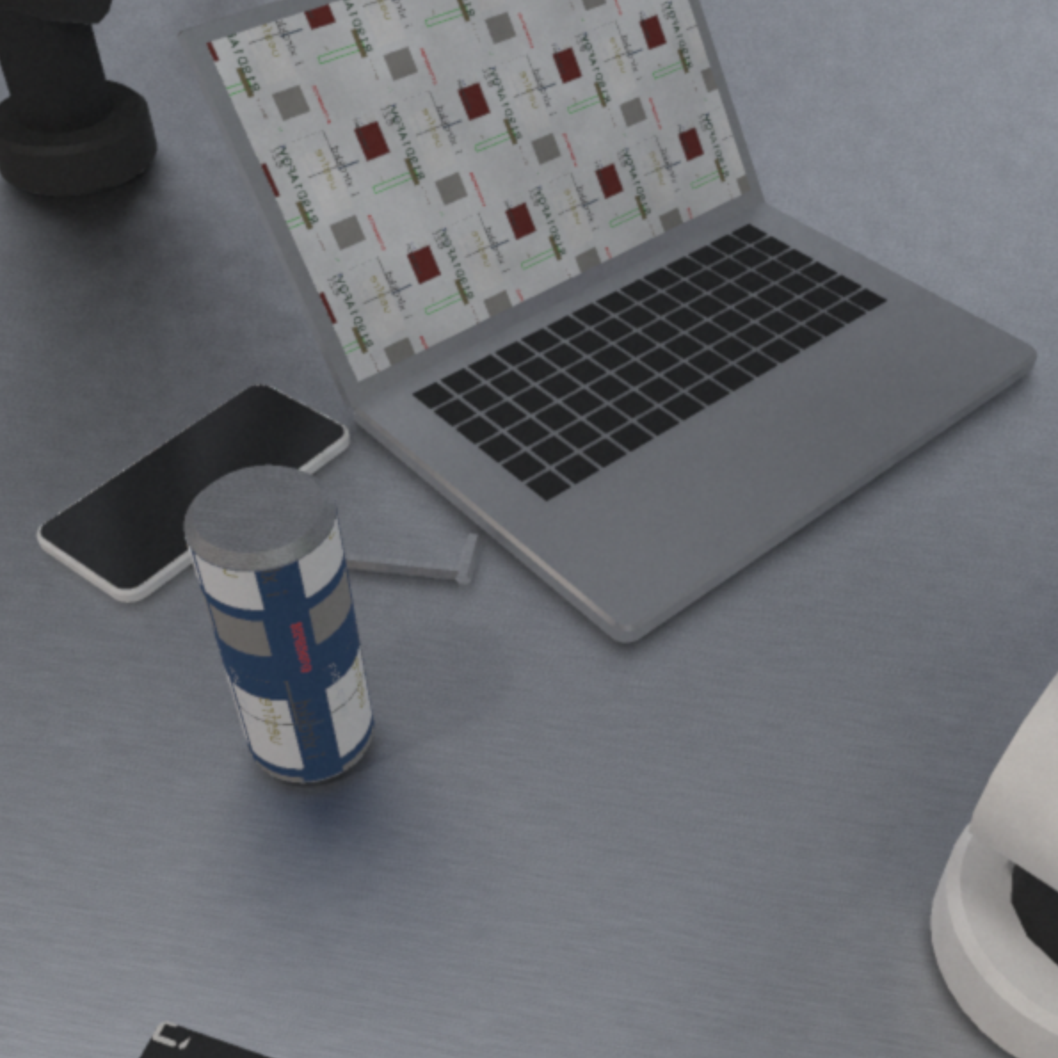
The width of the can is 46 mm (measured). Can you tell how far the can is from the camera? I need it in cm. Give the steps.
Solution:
True size = 4.6 cm (given)
Endpoints: (216, 637), (352, 610)
Size in the image = √((352 − 216)² + (637 − 610)²) = 139 px
Focal length ≈ 1280 px
Distance = focal length × true size ÷ size in the image = 1280 × 4.6 ÷ 139 = 42.4 cm
